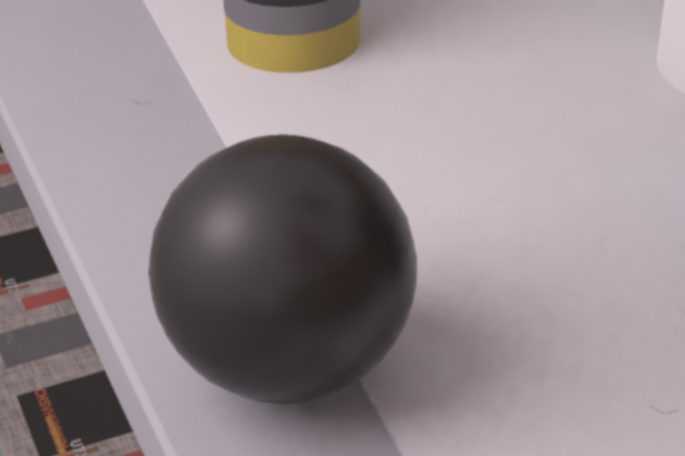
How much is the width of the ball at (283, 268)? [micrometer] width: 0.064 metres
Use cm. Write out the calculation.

Real size = 6.4 cm (your figure)
No estimate is needed, so the answer is 6.4 cm.
